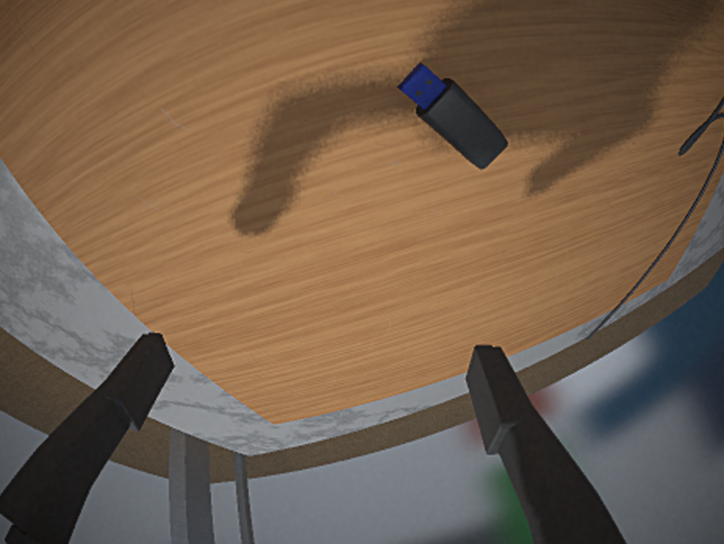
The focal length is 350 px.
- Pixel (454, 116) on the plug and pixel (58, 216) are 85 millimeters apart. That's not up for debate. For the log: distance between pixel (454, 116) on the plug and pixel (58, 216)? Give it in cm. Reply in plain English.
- Based on your figure, 8.5 cm.
